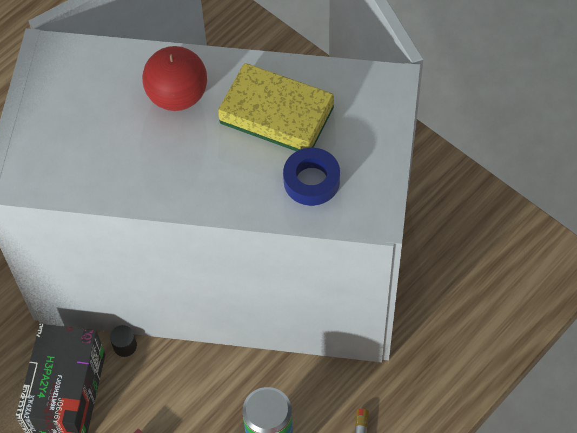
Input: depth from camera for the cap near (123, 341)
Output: about 1.56 m
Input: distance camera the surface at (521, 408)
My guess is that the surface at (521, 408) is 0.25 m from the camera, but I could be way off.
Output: about 2.2 m
